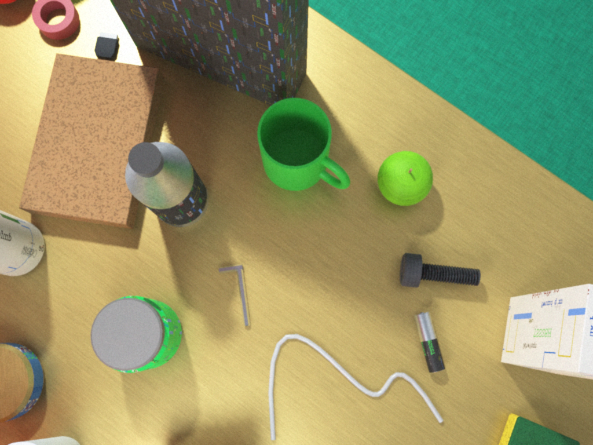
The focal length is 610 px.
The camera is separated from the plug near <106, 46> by 76 centimetres.
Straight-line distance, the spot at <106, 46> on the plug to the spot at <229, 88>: 16 centimetres.
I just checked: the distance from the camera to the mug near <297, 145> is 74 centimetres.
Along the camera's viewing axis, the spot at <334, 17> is 143 centimetres out.
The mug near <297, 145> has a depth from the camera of 74 centimetres.
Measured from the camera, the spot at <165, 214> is 65 centimetres away.
